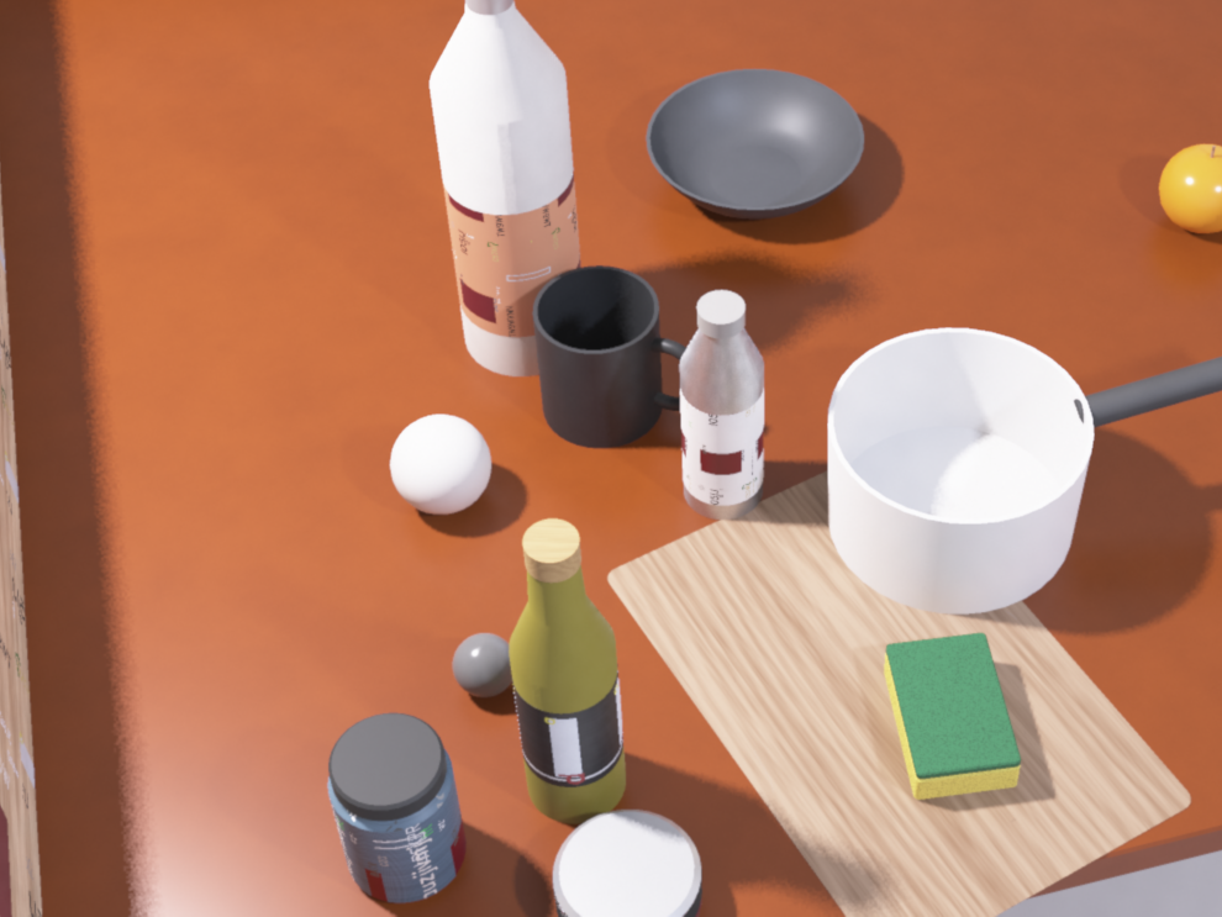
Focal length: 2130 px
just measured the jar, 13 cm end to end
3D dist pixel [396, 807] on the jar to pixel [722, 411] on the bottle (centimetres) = 39
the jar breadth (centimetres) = 8
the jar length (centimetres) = 13
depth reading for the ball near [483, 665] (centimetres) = 150
